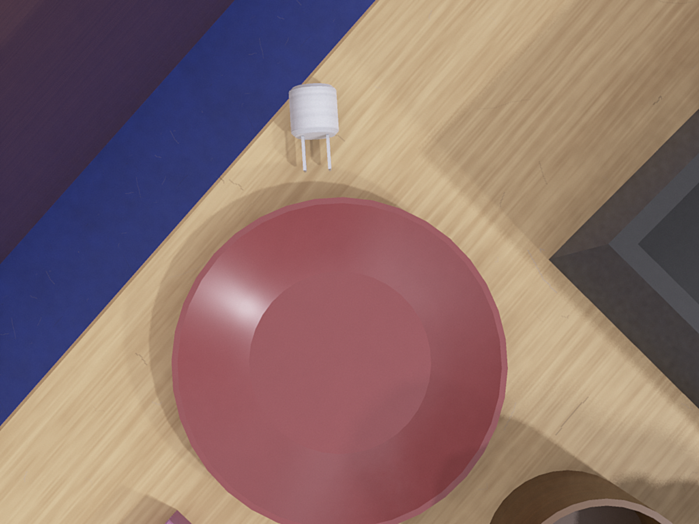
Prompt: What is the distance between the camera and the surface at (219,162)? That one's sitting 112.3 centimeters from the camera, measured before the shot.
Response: 112.3 centimeters

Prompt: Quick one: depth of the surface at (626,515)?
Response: about 41.1 centimeters

